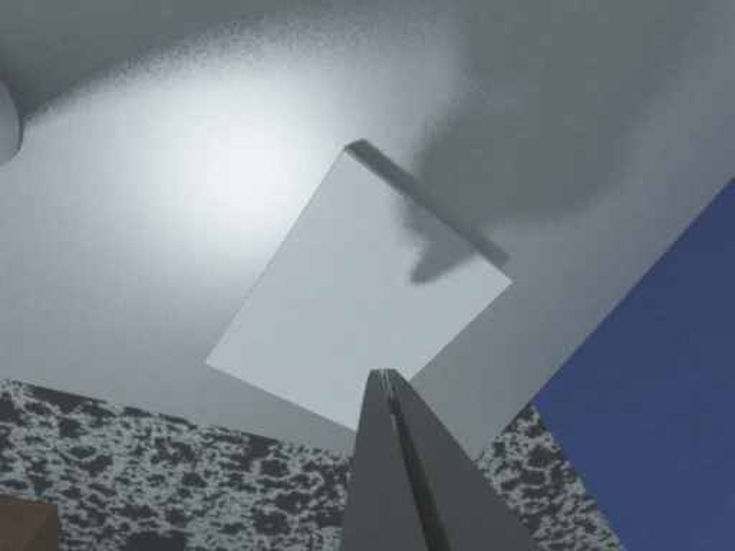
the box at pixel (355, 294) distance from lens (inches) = 8.8
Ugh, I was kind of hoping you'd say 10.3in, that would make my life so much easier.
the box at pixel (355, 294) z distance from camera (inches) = 8.8
